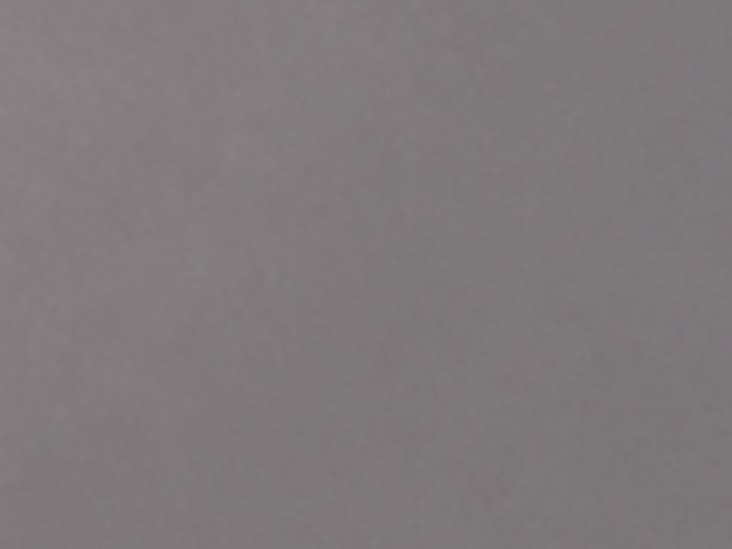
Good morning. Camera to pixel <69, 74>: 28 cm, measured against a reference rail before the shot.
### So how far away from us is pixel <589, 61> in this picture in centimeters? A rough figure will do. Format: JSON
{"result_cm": 28}

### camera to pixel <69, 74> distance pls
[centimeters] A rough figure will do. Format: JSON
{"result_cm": 28}

